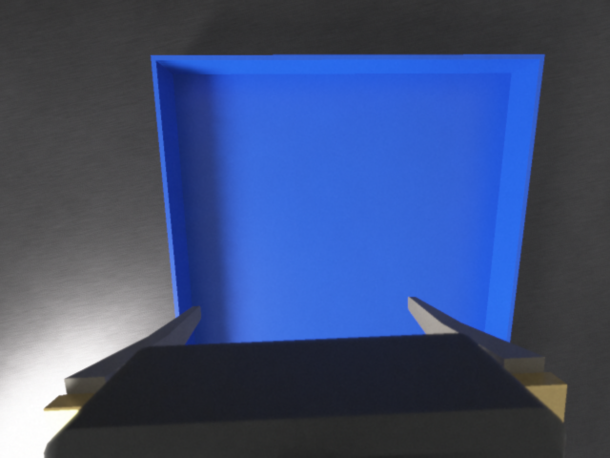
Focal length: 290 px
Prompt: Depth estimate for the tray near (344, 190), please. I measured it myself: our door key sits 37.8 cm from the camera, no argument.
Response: 27.3 cm

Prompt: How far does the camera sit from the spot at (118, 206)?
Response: 27.3 cm

